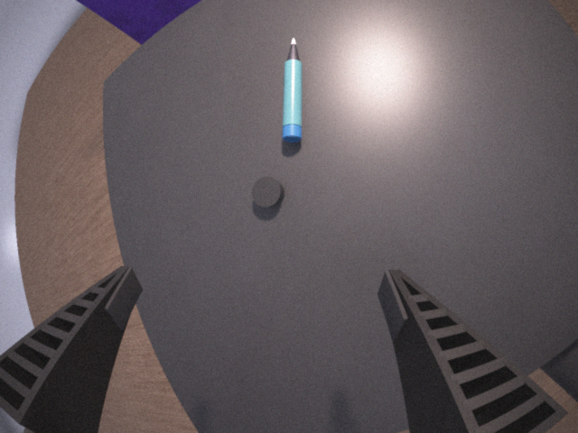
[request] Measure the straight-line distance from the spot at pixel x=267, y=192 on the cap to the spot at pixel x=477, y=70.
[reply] ~252 mm
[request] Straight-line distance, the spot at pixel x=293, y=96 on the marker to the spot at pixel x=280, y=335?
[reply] ~225 mm
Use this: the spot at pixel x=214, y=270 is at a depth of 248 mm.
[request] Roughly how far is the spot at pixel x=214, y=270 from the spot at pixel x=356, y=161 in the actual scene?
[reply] ~174 mm
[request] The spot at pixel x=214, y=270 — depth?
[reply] 248 mm
